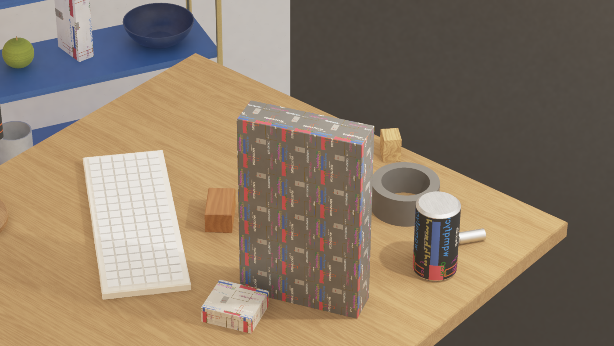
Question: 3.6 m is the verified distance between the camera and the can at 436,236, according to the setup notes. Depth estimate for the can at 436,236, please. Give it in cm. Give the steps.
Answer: Depth = 360.0 cm (as stated)
There's nothing to calculate: the depth is 360.0 cm.
